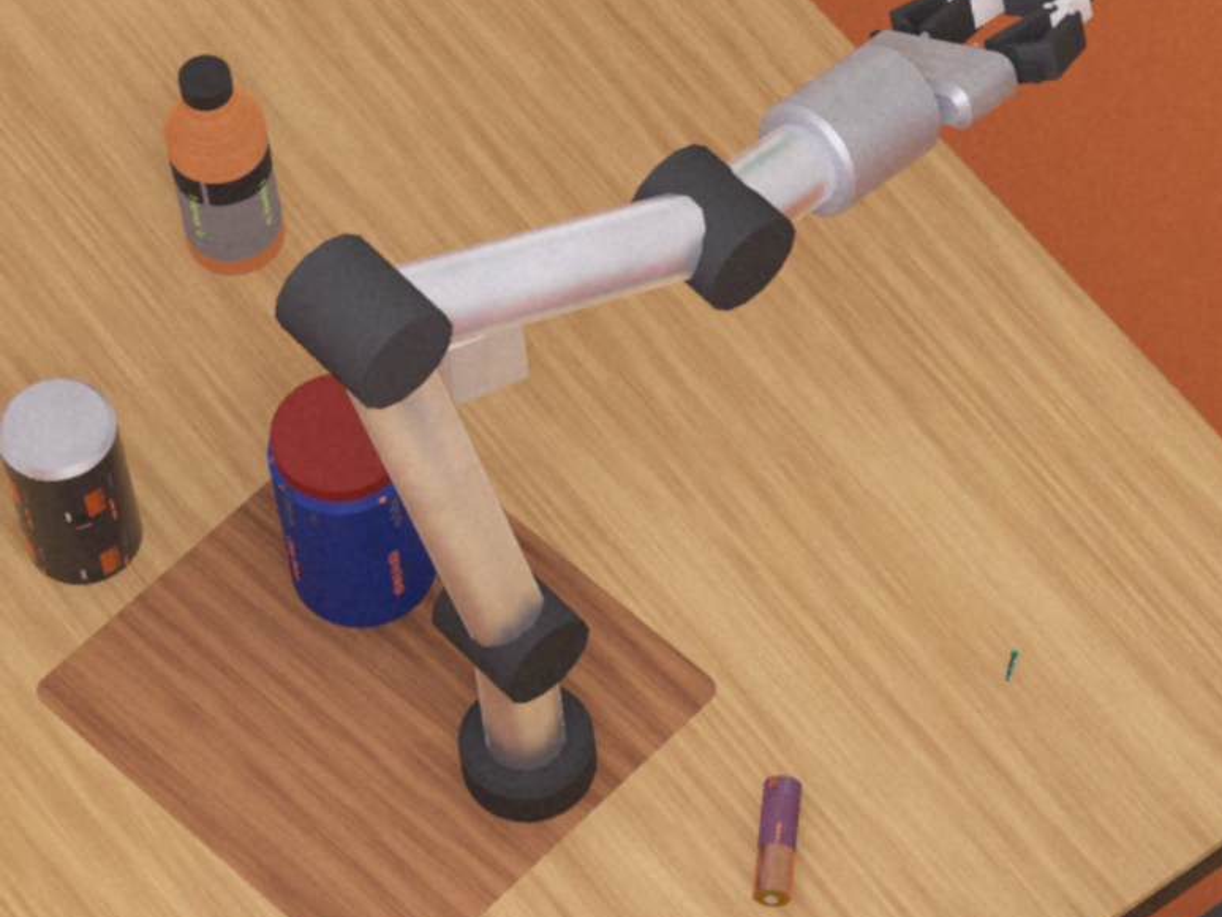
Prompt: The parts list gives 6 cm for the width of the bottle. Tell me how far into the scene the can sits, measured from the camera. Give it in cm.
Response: 305 cm

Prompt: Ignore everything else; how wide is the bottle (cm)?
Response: 6 cm

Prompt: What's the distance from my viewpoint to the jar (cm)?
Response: 302 cm

